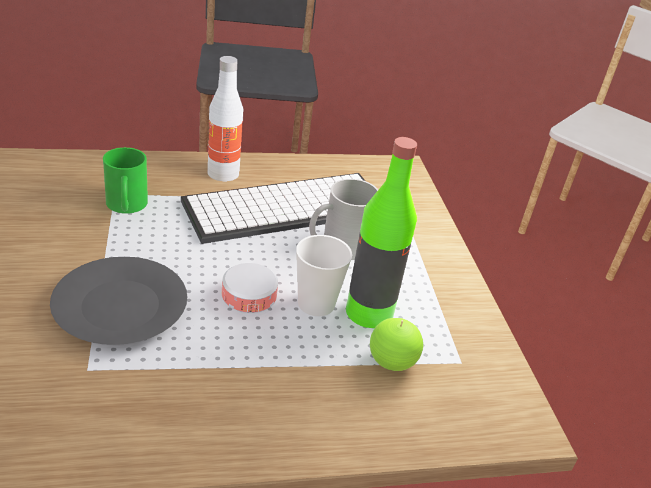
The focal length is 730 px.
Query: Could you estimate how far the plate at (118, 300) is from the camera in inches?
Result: ~42.9 inches.
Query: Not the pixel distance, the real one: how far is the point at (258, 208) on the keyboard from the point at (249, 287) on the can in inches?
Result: ~9.3 inches.
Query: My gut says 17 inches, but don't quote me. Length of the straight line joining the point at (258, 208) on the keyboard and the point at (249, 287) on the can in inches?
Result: ~9.3 inches.
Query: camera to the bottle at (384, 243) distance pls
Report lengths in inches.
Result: ~40.1 inches.
